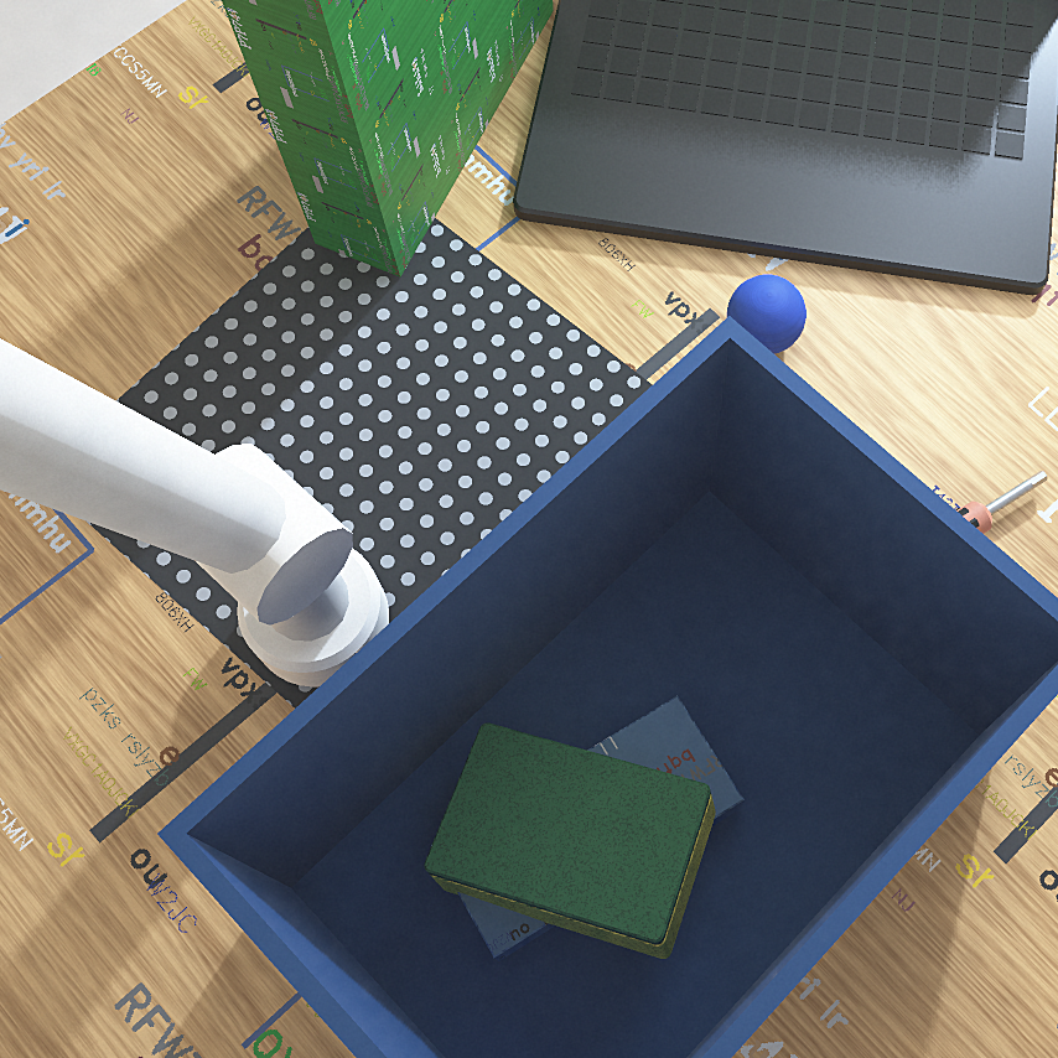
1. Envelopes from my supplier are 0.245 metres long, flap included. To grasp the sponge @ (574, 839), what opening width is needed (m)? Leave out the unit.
0.076
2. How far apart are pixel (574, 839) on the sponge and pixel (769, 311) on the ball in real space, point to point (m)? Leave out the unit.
0.292
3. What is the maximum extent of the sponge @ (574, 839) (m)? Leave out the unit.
0.116
